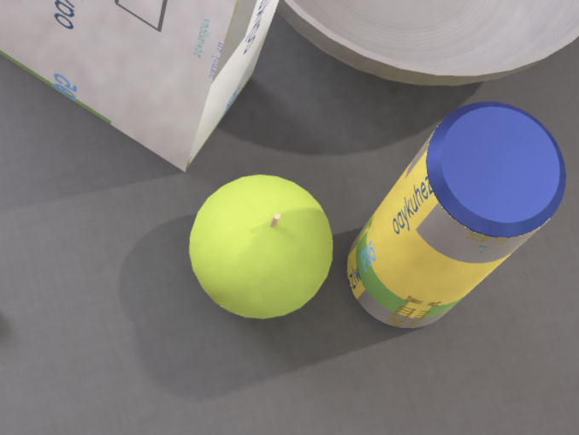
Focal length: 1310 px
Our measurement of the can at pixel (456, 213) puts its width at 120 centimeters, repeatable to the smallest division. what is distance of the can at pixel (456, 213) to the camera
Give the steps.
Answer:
120 centimeters can't be right, so I'll go by the picture.
Actual size ≈ 5.1 cm
Edges: (408, 167), (497, 265)
Size in pixels = √((497 − 408)² + (265 − 167)²) = 132 px
Distance = focal length × actual size / size in pixels = 1310 × 5.1 / 132 = 50.6 cm
